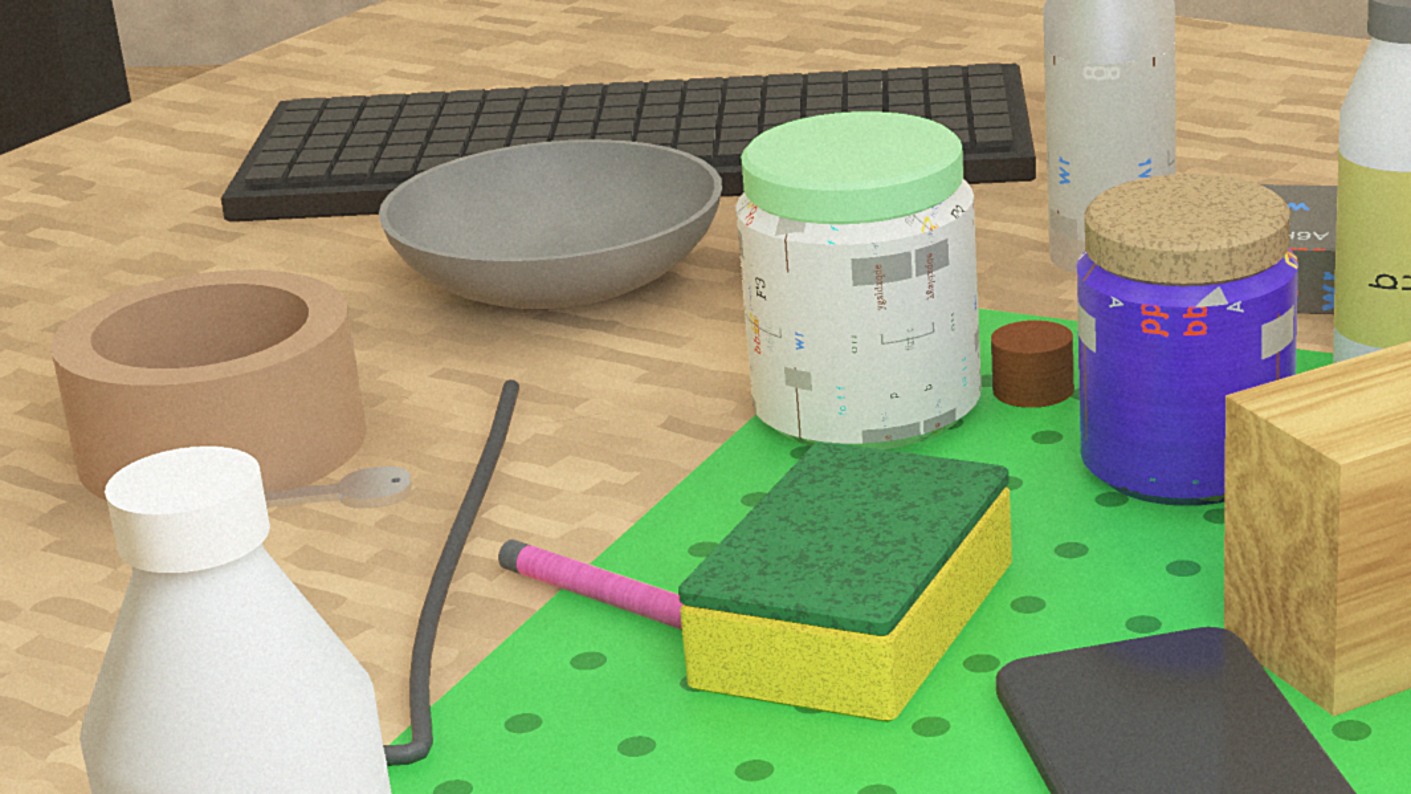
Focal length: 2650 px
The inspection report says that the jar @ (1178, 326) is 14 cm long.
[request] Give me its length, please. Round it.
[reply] 14 cm
